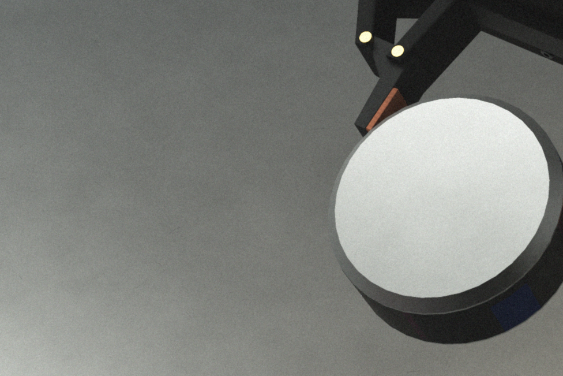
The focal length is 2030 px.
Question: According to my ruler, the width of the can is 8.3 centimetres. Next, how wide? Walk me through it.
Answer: Real size ≈ 8.3 cm (given)
Answer: 8.3 cm
